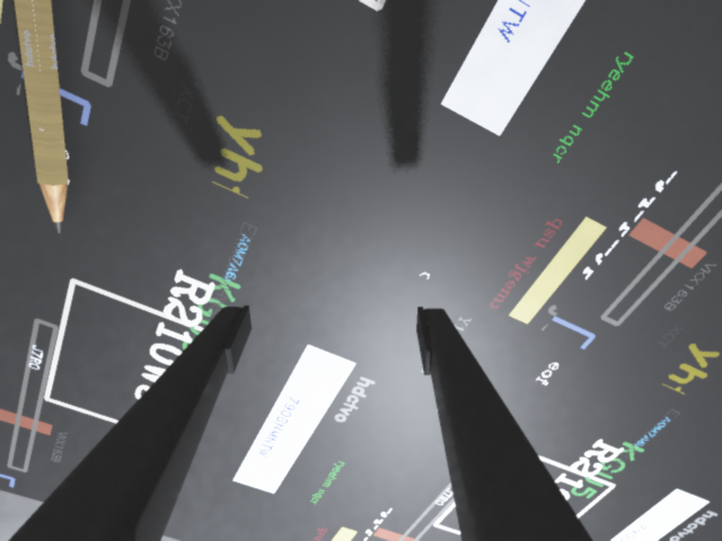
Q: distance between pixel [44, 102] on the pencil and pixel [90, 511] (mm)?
134 mm
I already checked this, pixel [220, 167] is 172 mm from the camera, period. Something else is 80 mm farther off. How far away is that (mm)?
252 mm
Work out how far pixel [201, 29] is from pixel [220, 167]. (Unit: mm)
45 mm
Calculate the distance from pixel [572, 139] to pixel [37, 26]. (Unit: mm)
178 mm
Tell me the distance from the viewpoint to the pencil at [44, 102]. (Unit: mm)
152 mm
